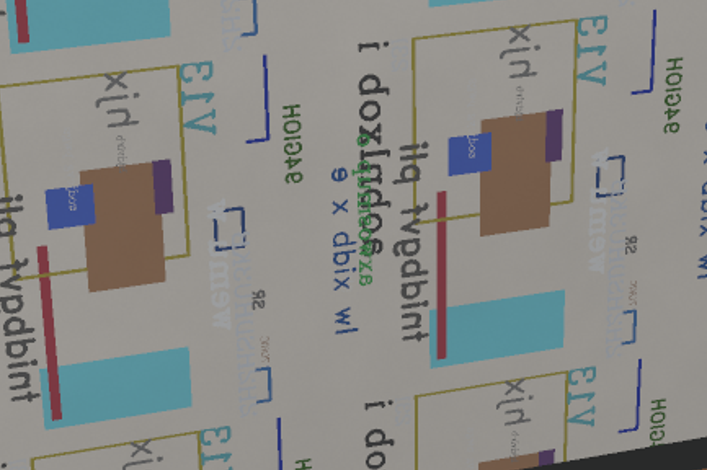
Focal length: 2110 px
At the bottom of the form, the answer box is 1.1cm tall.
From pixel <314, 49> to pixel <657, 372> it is 14.6cm.
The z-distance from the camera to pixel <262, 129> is 52.7cm.
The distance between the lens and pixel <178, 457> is 56.2cm.
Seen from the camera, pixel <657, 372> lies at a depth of 59.3cm.
